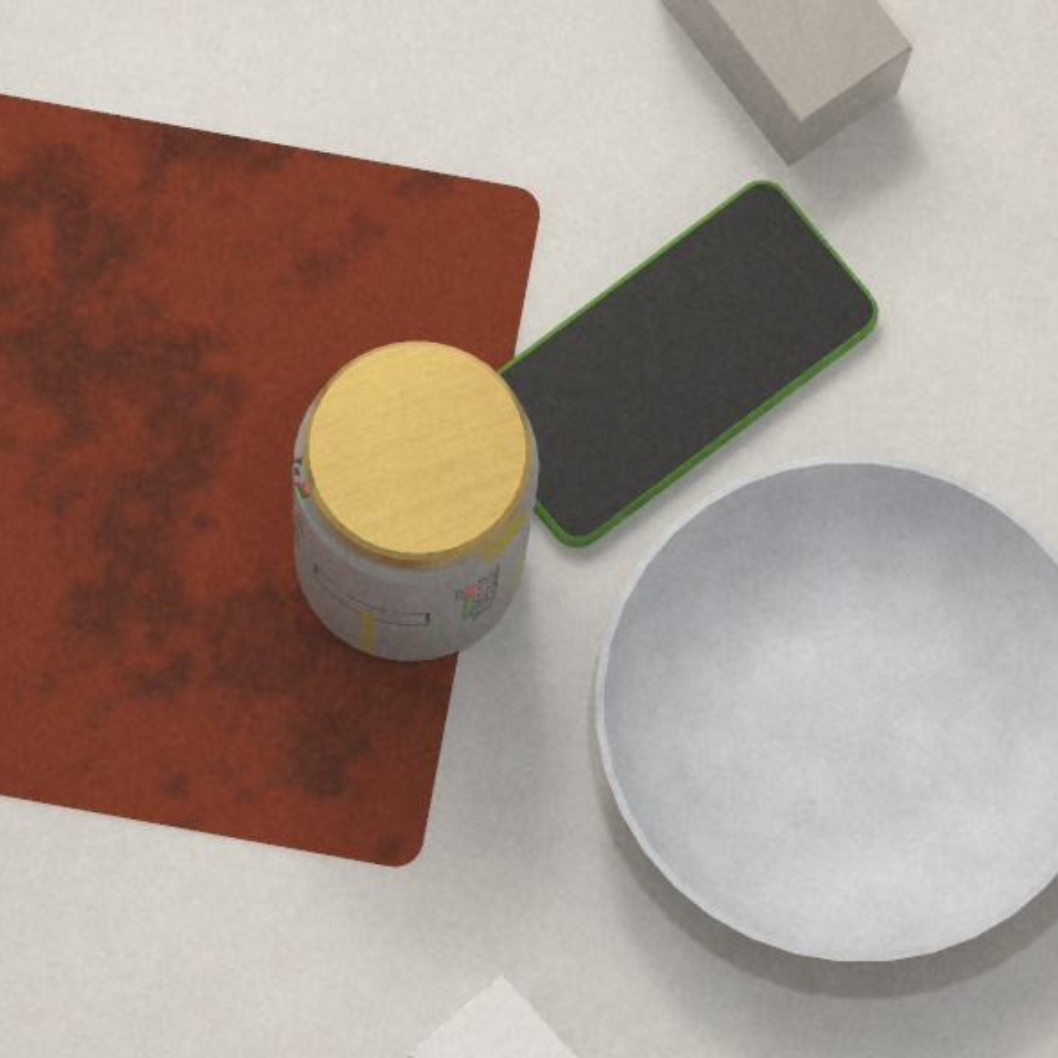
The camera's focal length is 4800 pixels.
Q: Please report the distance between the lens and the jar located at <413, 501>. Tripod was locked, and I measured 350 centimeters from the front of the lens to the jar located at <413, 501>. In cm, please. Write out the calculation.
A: Distance ≈ 350.0 cm, as given
No estimate is needed, so the answer is 350.0 cm.
